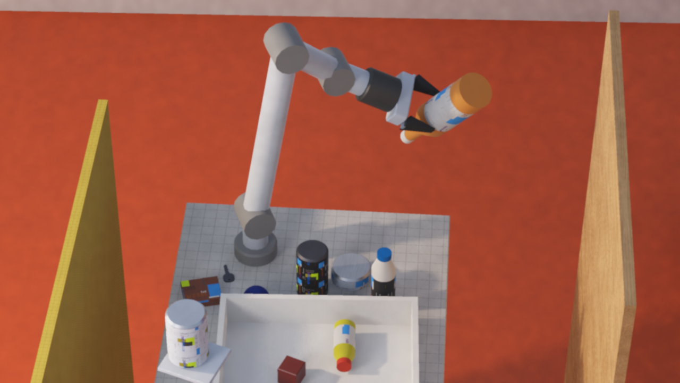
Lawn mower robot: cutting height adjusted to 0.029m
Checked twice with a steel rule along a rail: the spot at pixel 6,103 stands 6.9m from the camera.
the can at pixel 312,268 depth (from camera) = 4.6m
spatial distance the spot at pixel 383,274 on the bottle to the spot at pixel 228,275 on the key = 0.4m
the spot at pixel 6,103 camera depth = 6.9m
